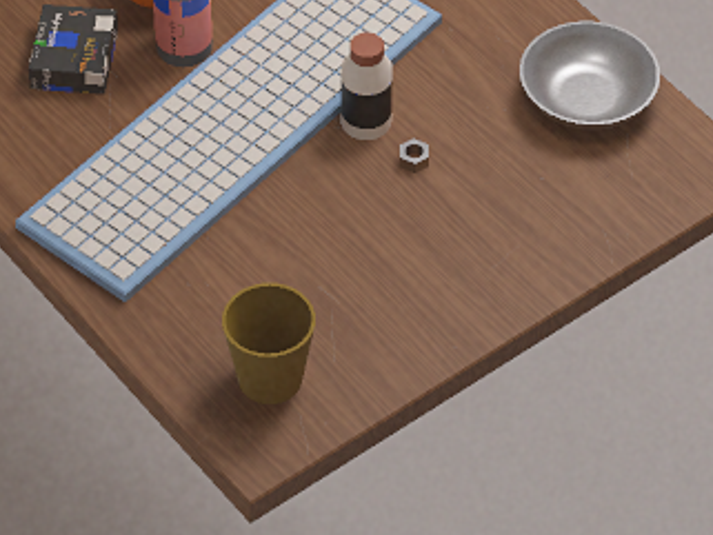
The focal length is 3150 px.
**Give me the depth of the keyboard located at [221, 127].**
282 cm.

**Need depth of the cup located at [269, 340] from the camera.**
267 cm.

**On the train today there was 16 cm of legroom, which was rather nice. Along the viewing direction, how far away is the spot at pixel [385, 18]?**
291 cm.

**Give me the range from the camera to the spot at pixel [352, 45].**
277 cm.

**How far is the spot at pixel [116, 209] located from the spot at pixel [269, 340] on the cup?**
20 cm.

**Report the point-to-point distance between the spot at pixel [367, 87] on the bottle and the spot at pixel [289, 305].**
25 cm.

